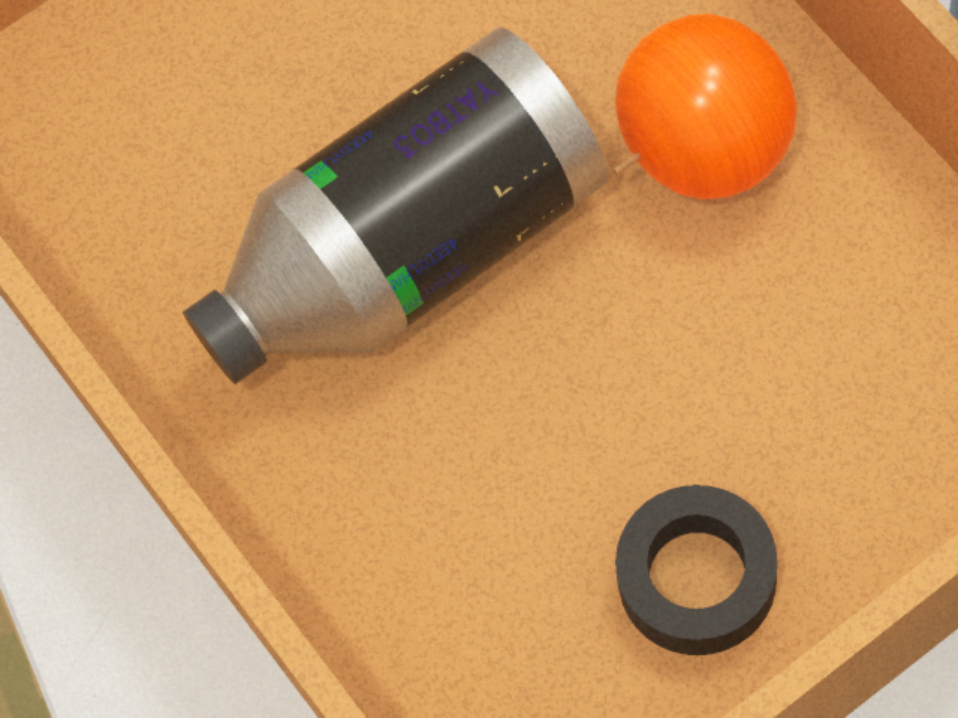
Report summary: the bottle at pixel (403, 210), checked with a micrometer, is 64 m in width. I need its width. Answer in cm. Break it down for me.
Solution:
64 m can't be right, so I'll go by the picture.
Distance from the camera ≈ 86.2 cm
Opposite edges: (331, 142), (442, 299)
Size in pixels = √((442 - 331)² + (299 - 142)²) = 192 px
Focal length ≈ 2580 px
Physical size = distance from the camera × size in pixels / focal length = 86.2 × 192 / 2580 = 6.4 cm
